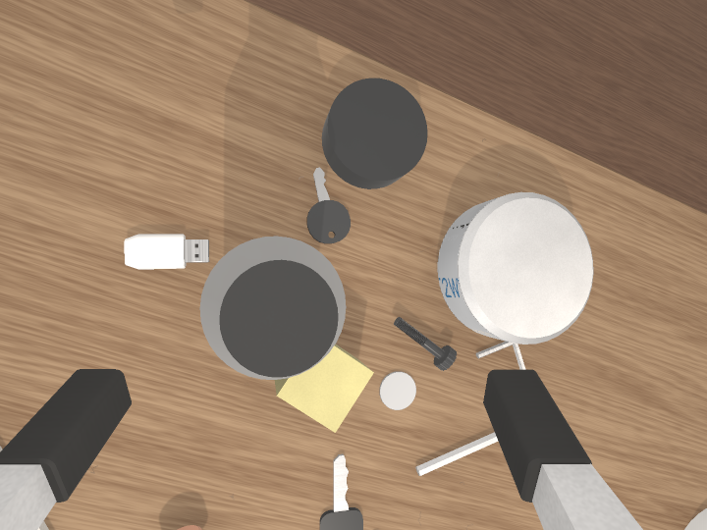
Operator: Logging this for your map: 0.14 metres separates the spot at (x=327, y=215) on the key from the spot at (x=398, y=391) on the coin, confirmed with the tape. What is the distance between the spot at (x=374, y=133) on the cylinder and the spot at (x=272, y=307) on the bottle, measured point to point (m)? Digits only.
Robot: 0.188
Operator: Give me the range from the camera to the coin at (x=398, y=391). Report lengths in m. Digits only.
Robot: 0.311
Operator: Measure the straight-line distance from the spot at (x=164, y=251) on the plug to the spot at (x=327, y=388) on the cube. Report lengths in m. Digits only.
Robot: 0.138
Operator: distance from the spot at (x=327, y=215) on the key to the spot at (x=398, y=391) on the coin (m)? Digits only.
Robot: 0.14
